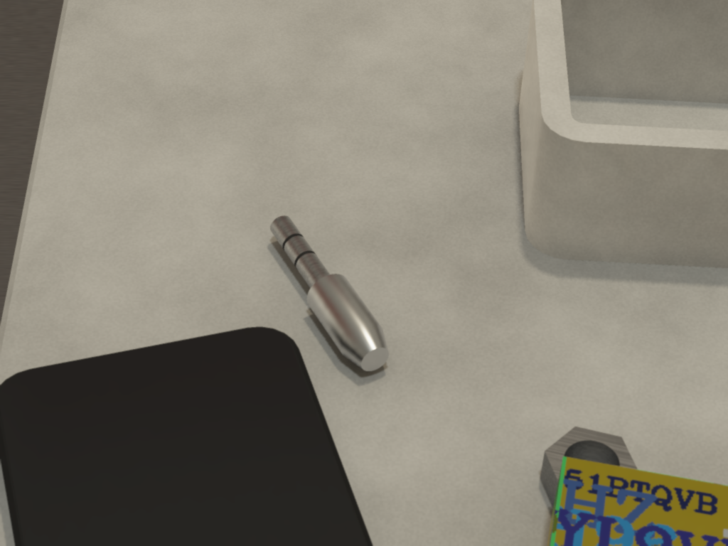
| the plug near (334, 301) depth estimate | 39 centimeters |
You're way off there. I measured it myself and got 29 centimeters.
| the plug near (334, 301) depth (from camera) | 29 centimeters |
